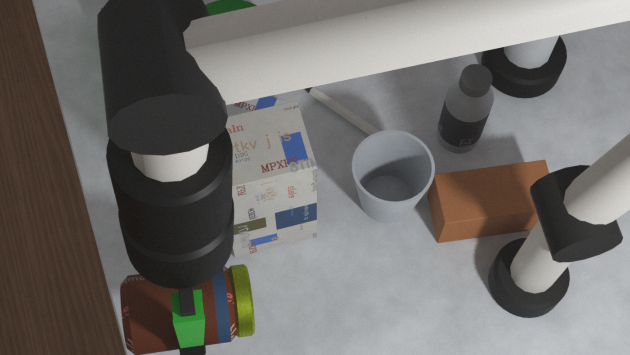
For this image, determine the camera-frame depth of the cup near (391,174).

85.6 cm

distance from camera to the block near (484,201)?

79.2 cm

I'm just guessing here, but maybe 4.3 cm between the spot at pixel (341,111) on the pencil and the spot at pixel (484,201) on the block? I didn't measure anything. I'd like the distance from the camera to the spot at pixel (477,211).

78.7 cm

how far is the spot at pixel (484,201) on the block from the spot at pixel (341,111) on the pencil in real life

19 cm

